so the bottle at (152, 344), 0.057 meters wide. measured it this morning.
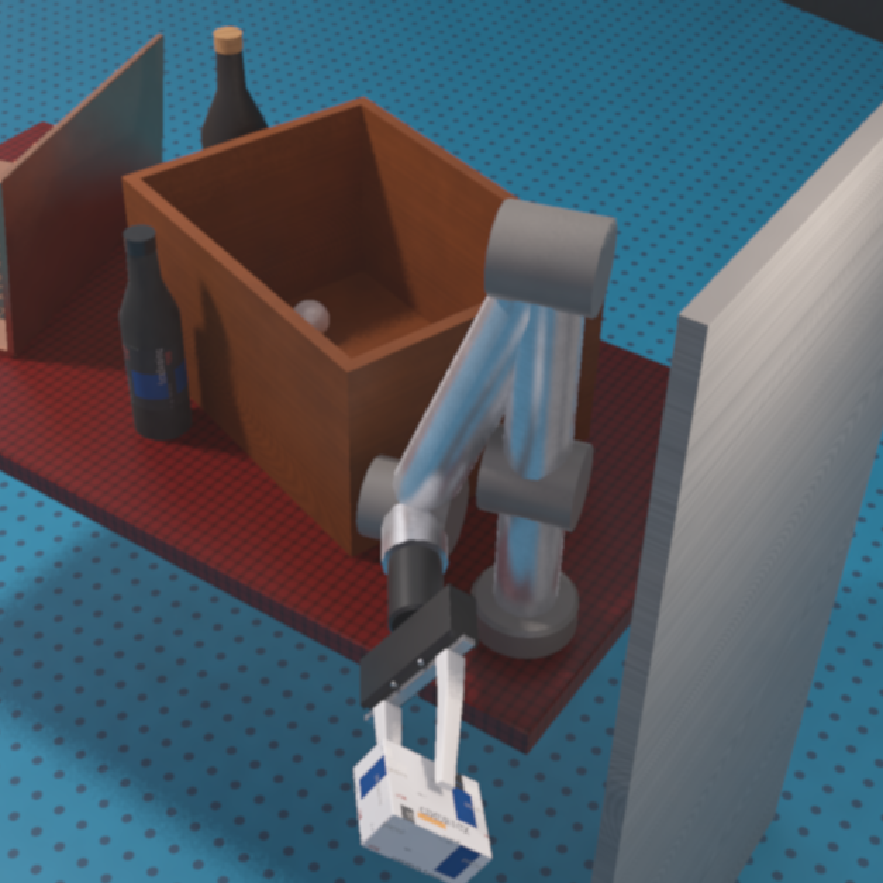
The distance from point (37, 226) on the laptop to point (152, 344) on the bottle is 0.238 meters.
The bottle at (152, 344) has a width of 0.057 meters.
